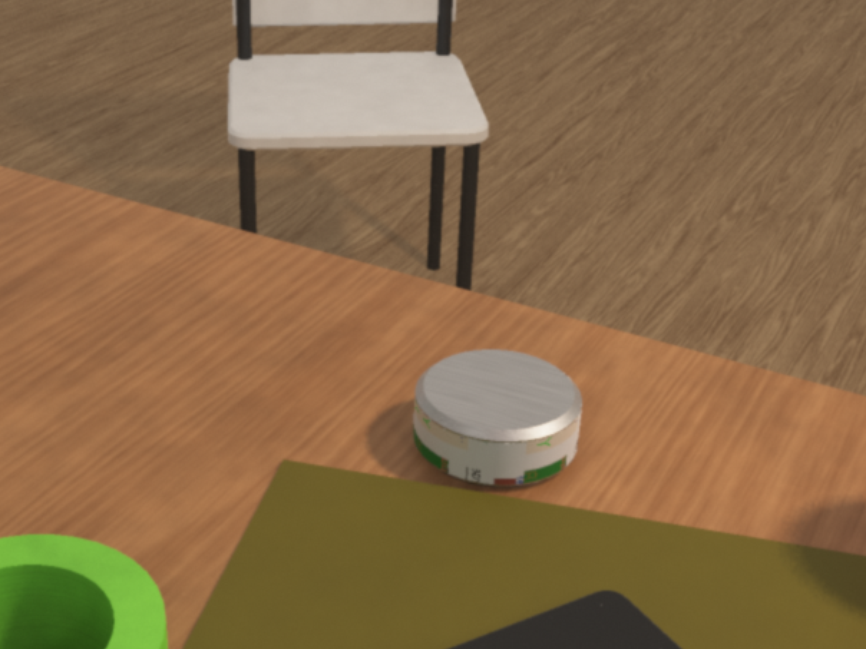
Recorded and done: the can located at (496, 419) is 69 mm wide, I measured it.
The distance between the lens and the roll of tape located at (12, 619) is 468 mm.
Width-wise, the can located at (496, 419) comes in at 69 mm.
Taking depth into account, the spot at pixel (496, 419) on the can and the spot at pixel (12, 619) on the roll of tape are 213 mm apart.
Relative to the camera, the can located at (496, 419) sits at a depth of 556 mm.
